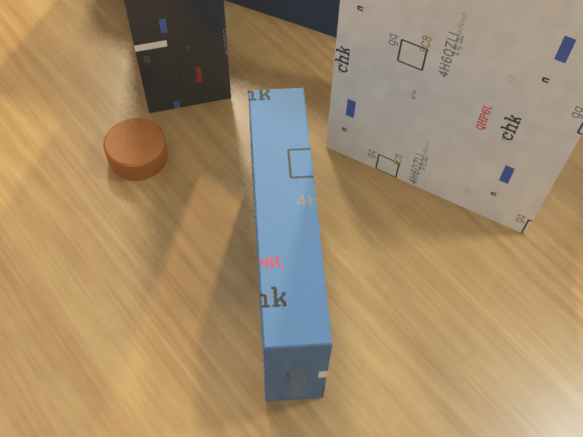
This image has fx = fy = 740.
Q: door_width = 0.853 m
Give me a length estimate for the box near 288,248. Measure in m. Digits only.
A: 0.192
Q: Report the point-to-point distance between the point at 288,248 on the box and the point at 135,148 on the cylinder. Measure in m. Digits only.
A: 0.173
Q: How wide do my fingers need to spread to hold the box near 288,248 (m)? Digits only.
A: 0.035
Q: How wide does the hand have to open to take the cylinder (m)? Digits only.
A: 0.043
